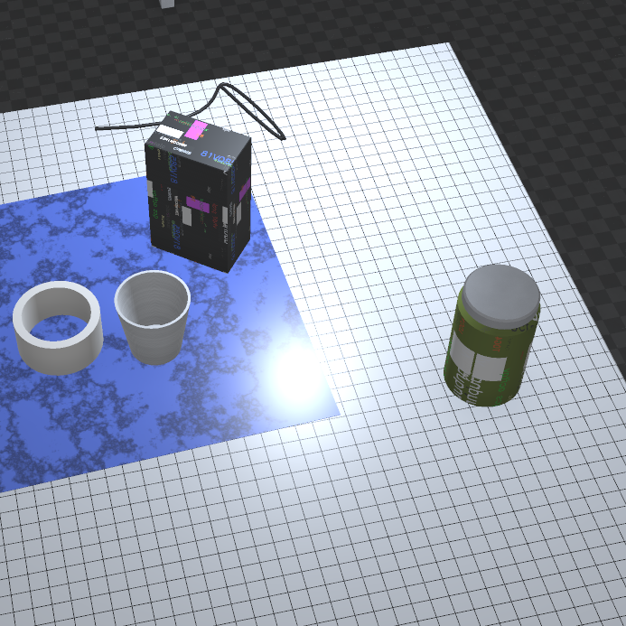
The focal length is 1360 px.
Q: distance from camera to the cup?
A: Its depth is about 151 cm.
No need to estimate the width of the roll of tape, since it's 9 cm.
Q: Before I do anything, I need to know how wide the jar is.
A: 8 cm
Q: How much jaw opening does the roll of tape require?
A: No need to estimate: it's 9 cm.
